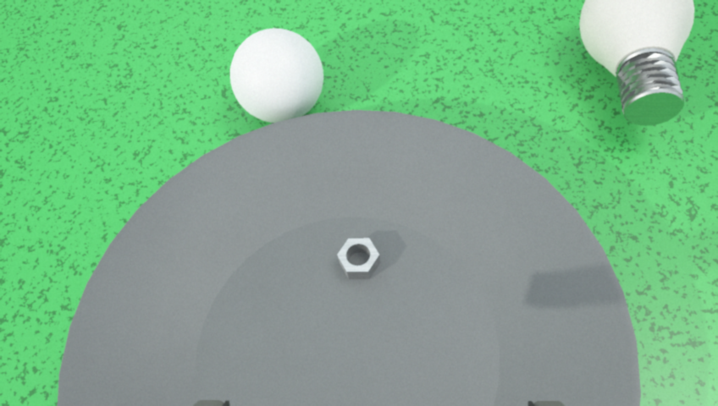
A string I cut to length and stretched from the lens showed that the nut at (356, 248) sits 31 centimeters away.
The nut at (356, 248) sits 31 centimeters from the camera.
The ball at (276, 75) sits 33 centimeters from the camera.
